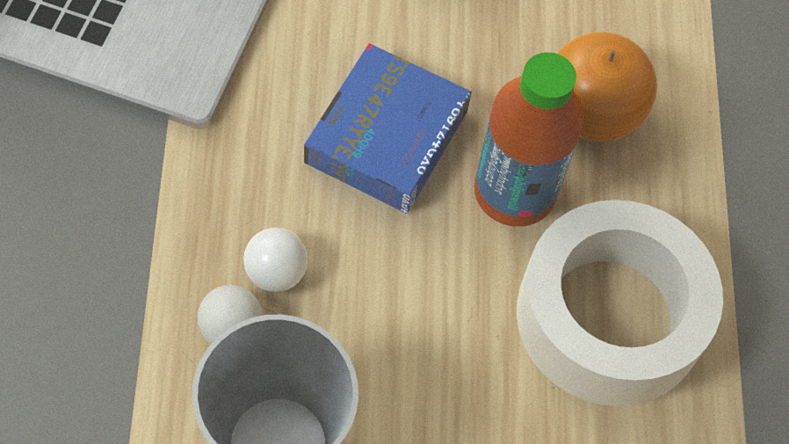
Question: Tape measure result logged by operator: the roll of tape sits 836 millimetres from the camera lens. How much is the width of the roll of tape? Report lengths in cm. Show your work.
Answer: Depth = 83.6 cm (given)
Opposite edges: (535, 248), (698, 356)
Span in pixels = √((698 − 535)² + (356 − 248)²) = 196 px
Focal length ≈ 1410 px
True span = depth × span in pixels ÷ focal length = 83.6 × 196 ÷ 1410 = 11.6 cm
